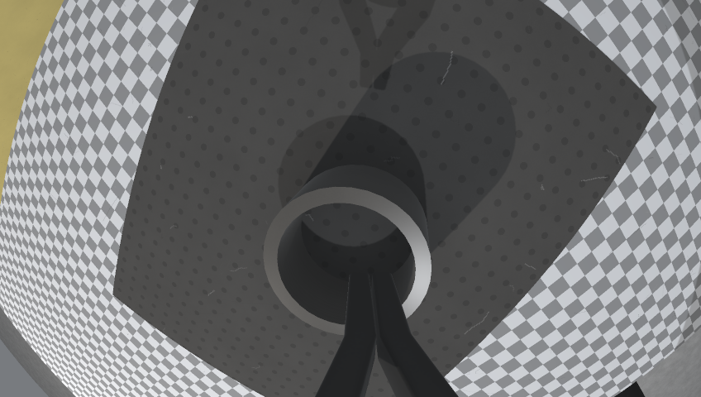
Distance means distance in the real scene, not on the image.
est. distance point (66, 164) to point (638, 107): 46.5 cm.
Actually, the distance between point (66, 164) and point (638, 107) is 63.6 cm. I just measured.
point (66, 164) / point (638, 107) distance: 63.6 cm.
